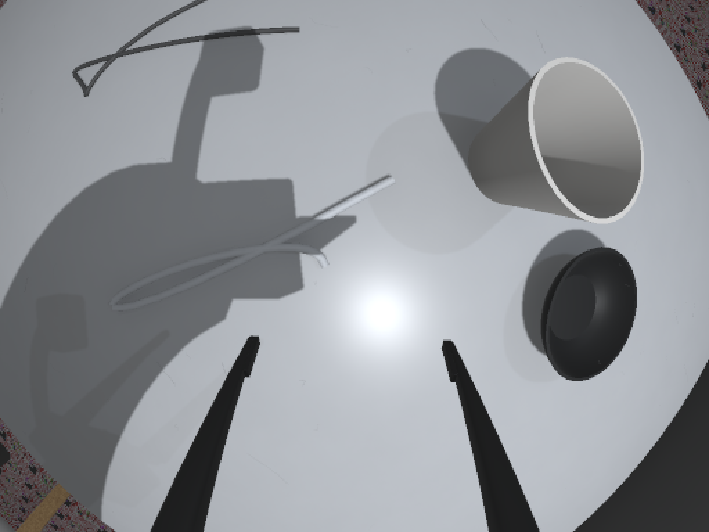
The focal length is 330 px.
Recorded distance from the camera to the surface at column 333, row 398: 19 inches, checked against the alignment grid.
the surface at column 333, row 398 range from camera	19 inches
